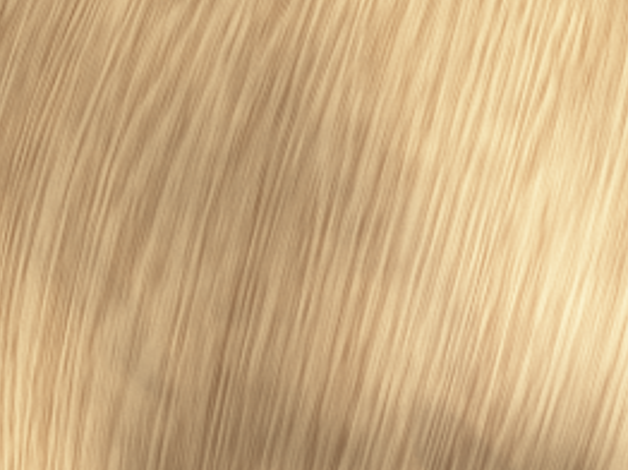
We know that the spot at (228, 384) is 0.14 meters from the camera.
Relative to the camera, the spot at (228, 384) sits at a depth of 0.14 meters.
